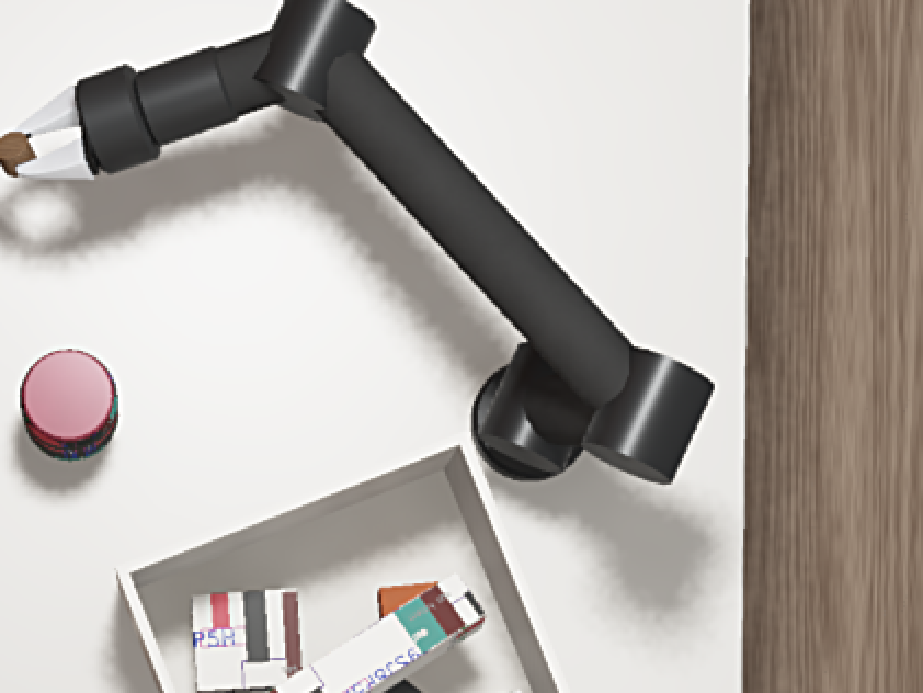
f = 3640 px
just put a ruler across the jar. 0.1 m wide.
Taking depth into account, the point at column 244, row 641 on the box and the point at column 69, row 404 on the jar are 0.31 m apart.
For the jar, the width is 0.1 m.
